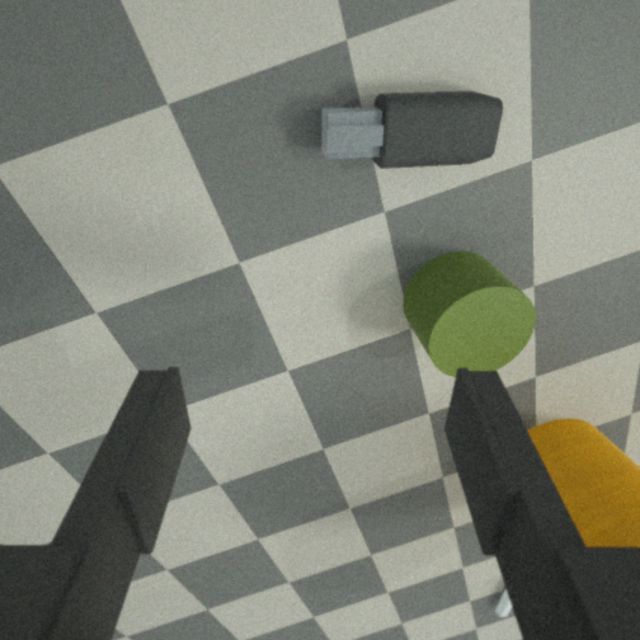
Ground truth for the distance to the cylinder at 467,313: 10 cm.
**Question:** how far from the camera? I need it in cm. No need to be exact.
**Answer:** 10 cm, going by the figure you gave.

